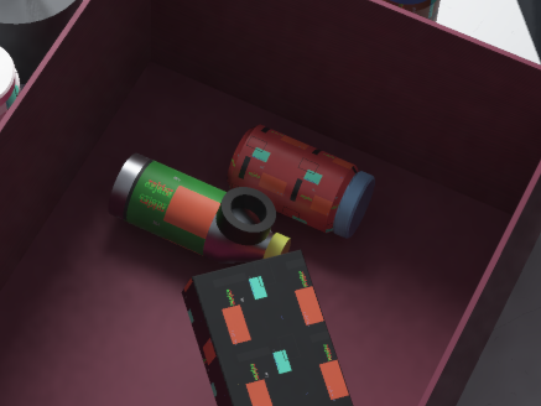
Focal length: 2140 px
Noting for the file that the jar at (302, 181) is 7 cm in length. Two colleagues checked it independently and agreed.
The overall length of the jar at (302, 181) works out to 7 cm.
